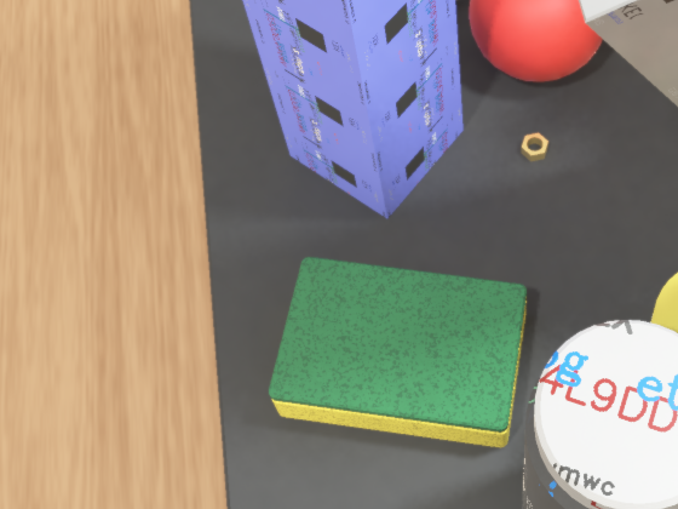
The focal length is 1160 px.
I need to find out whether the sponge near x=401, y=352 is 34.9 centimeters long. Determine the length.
approx. 11 centimeters

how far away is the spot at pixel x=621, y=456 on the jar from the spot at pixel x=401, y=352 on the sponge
approx. 17.3 centimeters

